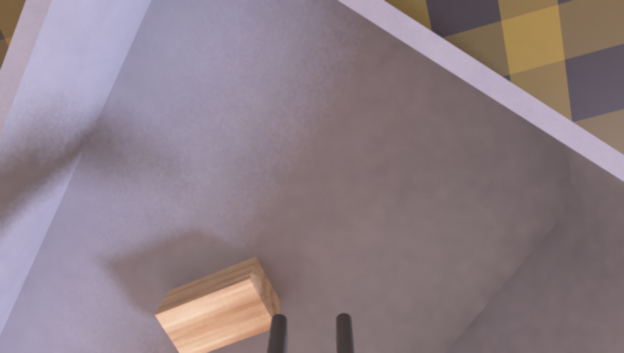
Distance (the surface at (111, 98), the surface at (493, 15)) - 150 mm
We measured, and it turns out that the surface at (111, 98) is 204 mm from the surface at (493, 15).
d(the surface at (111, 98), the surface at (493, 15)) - 204 mm
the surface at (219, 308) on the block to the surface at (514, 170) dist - 182 mm
